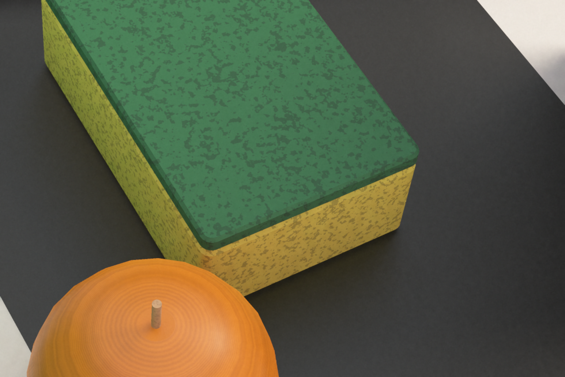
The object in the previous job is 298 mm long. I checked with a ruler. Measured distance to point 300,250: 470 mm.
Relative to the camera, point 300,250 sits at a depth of 470 mm.
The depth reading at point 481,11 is 555 mm.
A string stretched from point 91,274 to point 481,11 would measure 176 mm.
